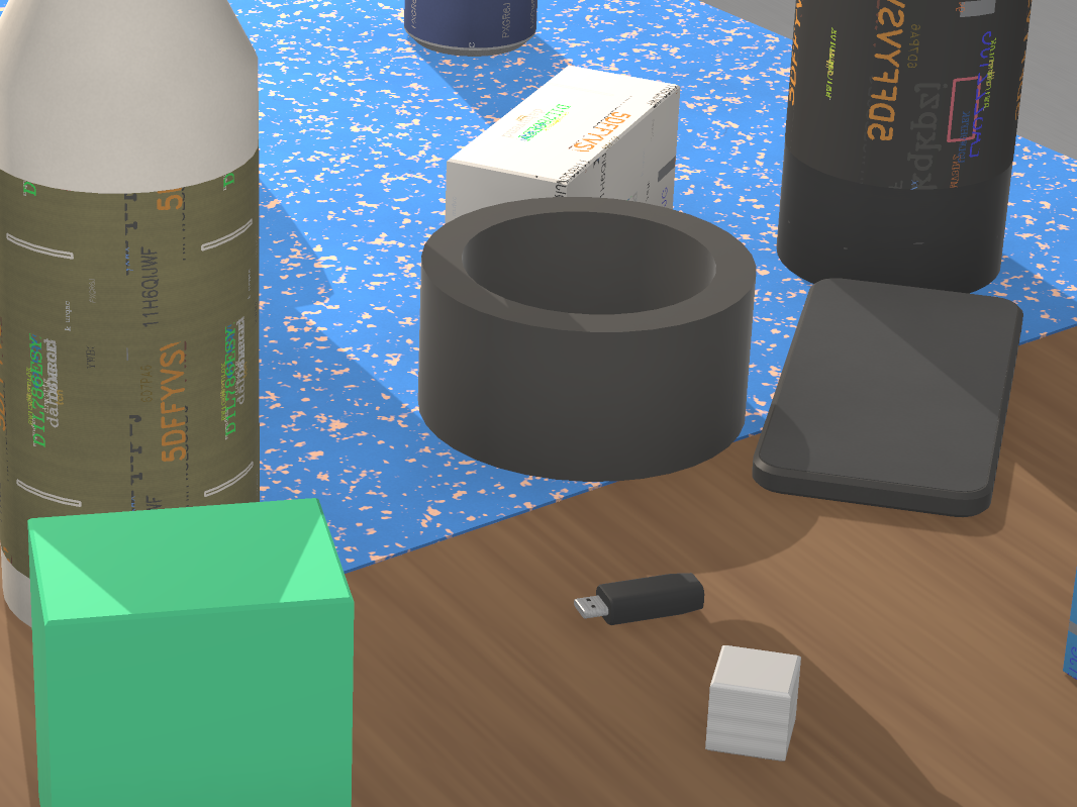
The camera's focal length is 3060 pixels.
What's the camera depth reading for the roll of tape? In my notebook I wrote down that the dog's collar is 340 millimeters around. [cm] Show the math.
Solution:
True span ≈ 9.8 cm
Edge pixels: (419, 328), (750, 350)
Span in pixels = √((750 - 419)² + (350 - 328)²) = 332 px
Depth = focal length × true span / span in pixels = 3060 × 9.8 / 332 = 90.3 cm
